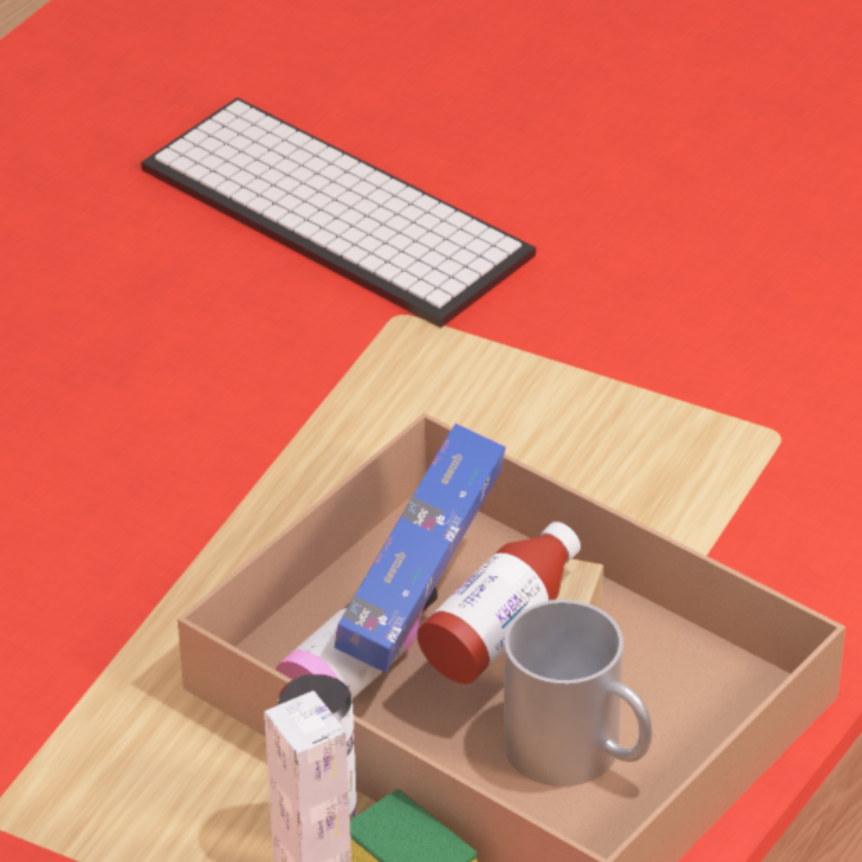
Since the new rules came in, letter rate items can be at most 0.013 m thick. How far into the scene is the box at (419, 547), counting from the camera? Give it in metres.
approx. 2.5 m
